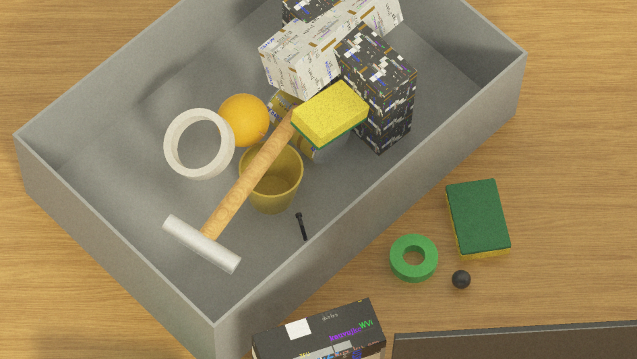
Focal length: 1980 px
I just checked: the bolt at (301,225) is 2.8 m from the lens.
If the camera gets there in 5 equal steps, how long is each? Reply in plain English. Going by the figure you gave, it's 0.56 m.
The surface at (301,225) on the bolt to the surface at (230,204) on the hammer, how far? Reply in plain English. Straight line: 0.18 m.
